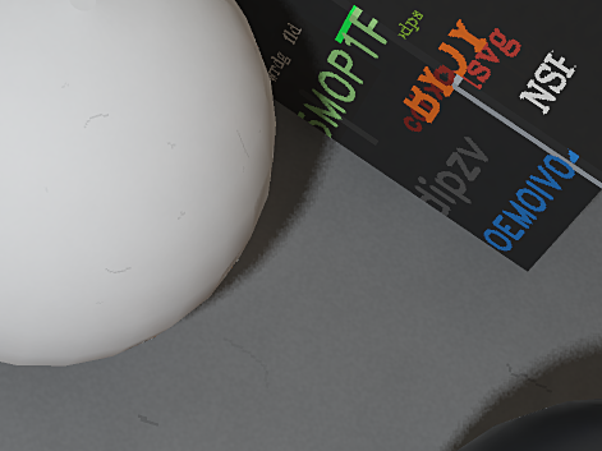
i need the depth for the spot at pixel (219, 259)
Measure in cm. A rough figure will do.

20 cm

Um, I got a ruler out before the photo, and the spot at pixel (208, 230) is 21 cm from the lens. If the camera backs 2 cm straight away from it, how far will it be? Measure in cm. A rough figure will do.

23 cm

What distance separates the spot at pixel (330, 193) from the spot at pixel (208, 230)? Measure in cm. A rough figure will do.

6 cm

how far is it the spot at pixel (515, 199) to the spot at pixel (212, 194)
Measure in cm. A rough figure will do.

7 cm

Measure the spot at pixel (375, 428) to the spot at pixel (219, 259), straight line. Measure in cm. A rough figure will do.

5 cm

